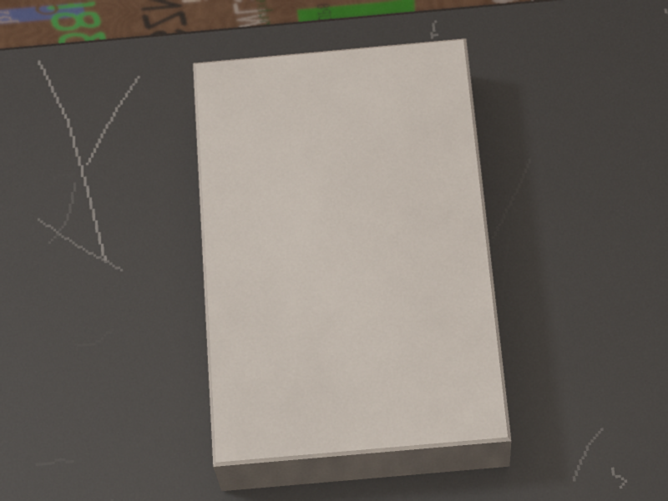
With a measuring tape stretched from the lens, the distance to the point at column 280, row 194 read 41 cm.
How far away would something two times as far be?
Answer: 82 cm.
